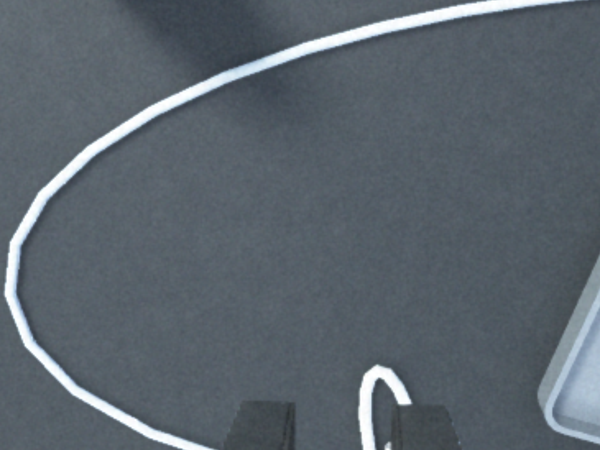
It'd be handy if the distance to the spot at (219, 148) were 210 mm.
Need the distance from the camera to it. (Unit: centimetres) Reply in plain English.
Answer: I'd estimate 28.5 cm.
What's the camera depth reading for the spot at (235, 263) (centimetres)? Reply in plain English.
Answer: It's 30.3 cm away.
